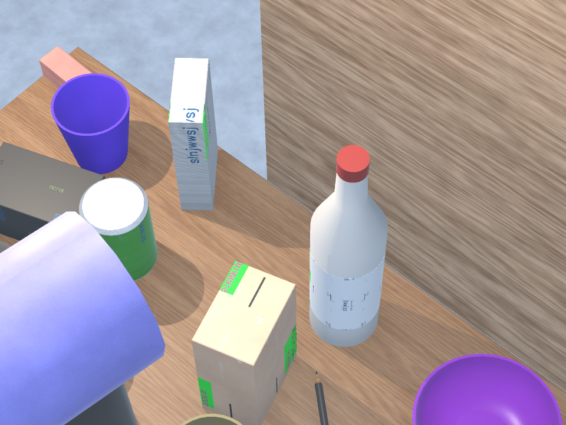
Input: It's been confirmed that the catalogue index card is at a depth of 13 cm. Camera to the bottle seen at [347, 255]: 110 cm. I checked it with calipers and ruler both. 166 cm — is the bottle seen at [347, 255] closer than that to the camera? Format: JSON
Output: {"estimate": true}
